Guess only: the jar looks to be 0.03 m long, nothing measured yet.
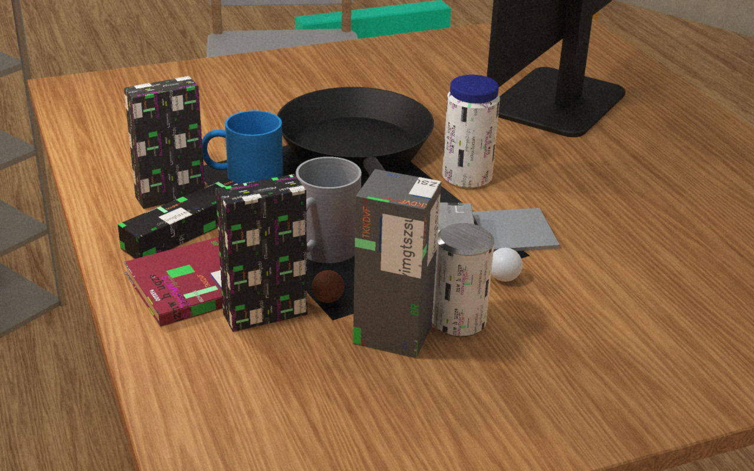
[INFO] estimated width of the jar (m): 0.07
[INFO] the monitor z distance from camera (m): 1.87
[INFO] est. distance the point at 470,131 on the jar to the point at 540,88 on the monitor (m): 0.38
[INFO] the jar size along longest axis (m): 0.16
